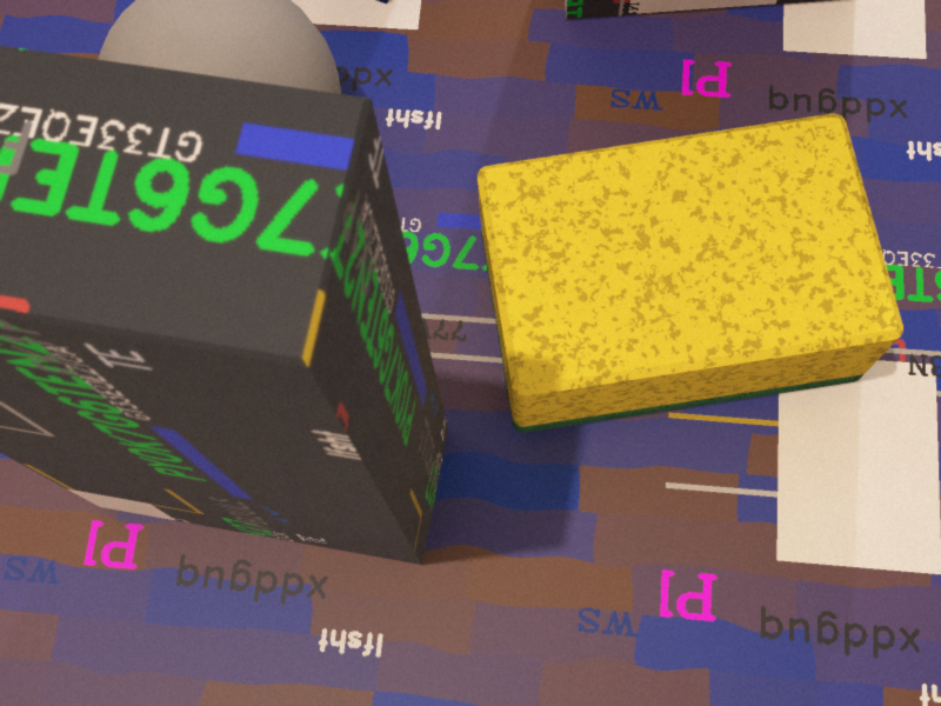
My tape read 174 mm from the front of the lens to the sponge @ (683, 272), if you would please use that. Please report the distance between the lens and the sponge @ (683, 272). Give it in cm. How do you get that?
Depth = 17.4 cm (your figure)
There's nothing to calculate: the depth is 17.4 cm.
